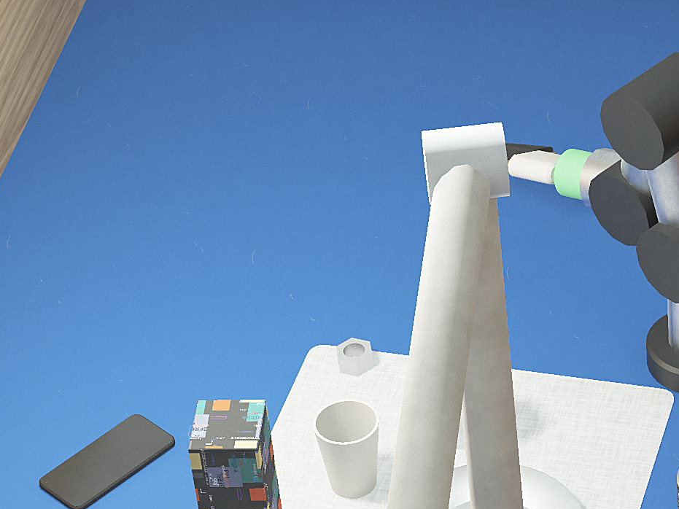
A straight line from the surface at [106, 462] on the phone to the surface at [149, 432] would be 6 cm long.
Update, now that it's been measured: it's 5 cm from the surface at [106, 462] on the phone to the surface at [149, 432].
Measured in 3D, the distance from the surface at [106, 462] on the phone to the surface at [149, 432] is 5 cm.
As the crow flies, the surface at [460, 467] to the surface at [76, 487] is 34 cm.
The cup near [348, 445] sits 242 cm from the camera.
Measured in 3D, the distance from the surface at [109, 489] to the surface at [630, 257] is 55 cm.
